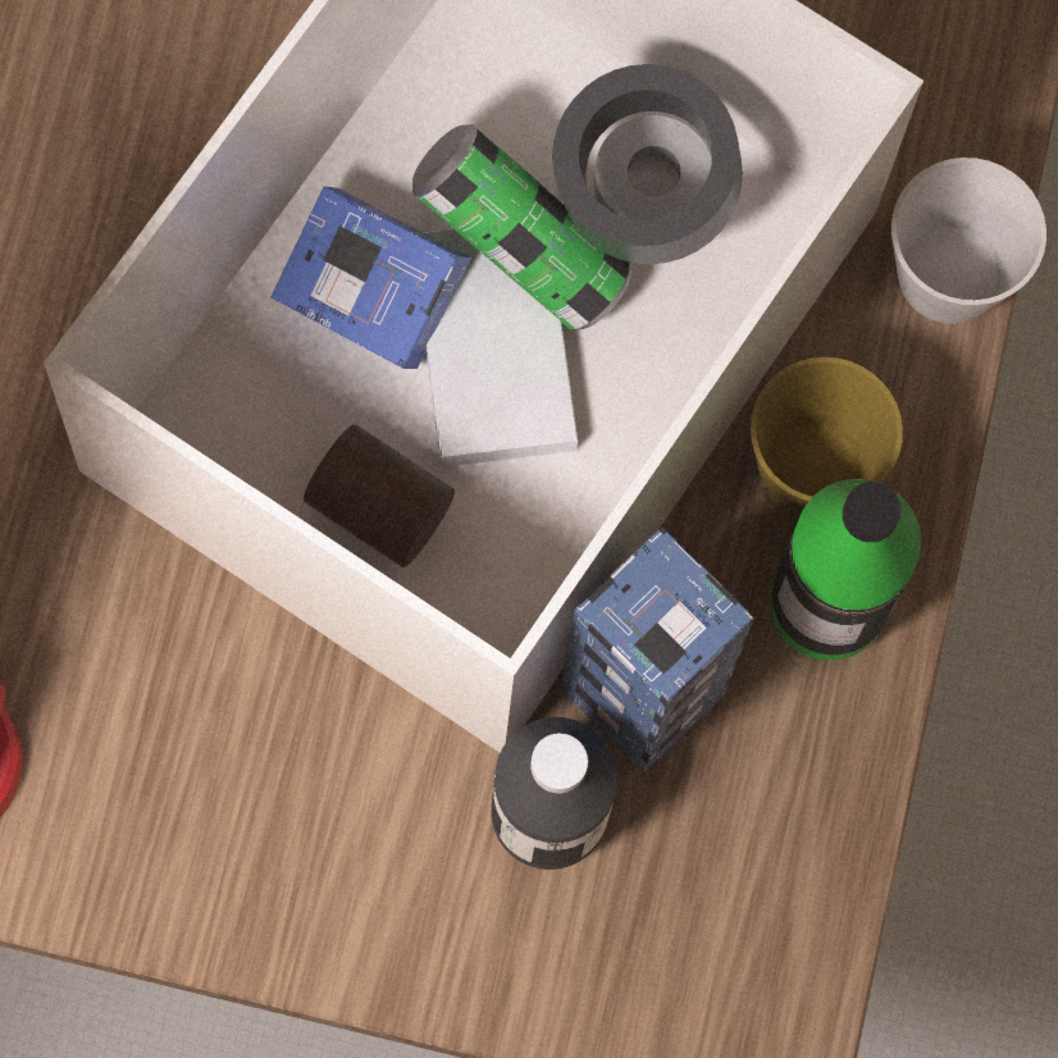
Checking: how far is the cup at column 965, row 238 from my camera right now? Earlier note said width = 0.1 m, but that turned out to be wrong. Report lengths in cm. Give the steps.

True size ~ 9.4 cm
Opposite edges: (898, 279), (1030, 189)
Size in pixels = sqrt((1030 - 898)**2 + (279 - 189)**2) = 160 px
Focal length ~ 3730 px
Distance = focal length * true size / size in pixels = 3730 * 9.4 / 160 = 219.1 cm
